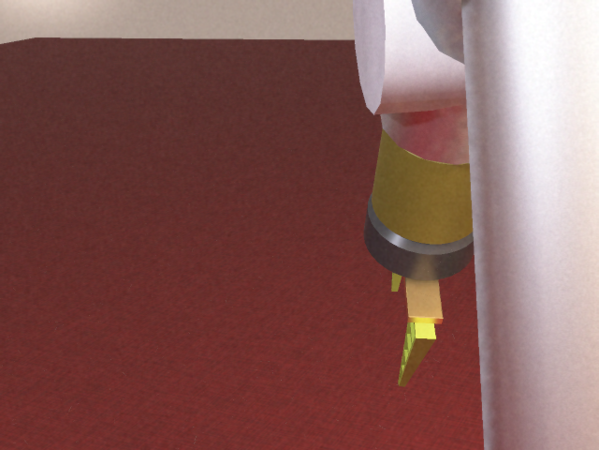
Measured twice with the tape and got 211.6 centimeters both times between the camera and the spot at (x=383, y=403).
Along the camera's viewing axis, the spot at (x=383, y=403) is 211.6 centimeters out.
